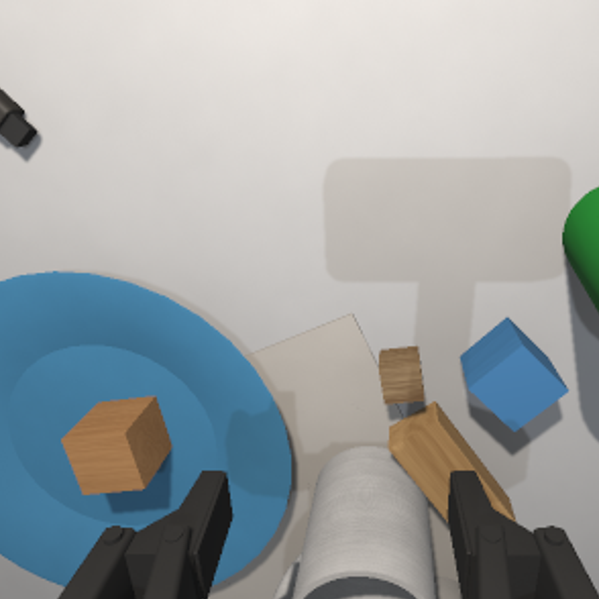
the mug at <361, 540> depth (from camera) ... 9.3 inches.
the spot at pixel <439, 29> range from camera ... 8.5 inches.
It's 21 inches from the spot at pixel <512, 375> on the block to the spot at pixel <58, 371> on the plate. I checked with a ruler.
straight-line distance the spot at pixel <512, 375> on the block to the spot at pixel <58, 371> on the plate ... 21 inches.
